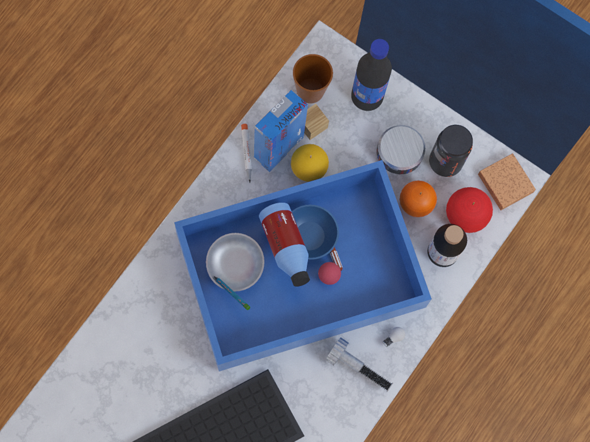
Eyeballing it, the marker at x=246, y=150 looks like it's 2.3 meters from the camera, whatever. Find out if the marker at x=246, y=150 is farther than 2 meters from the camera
yes
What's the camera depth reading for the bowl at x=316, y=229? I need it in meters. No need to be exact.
2.3 meters
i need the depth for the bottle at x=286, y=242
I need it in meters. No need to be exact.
2.2 meters
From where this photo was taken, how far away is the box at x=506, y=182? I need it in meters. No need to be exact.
2.3 meters
